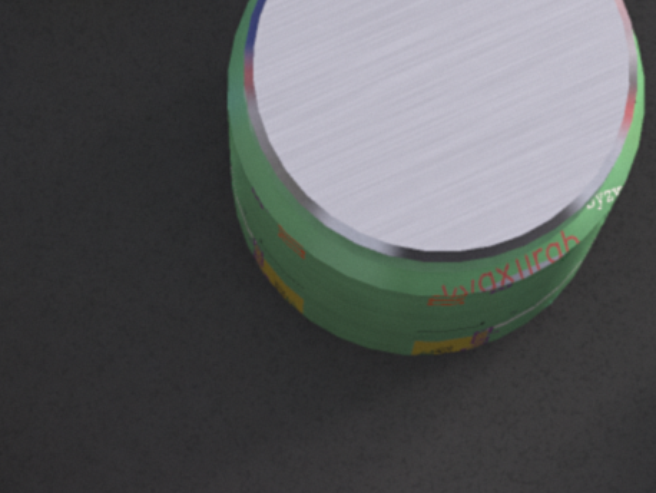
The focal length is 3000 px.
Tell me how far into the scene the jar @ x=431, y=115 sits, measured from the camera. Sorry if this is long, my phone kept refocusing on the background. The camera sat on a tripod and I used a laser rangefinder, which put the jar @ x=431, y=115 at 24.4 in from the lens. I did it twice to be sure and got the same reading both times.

The camera sees the jar @ x=431, y=115 at a depth of 24.4 in.

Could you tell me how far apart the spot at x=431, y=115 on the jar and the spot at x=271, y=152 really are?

Measured point to point, the spot at x=431, y=115 on the jar and the spot at x=271, y=152 are 1.3 in apart.

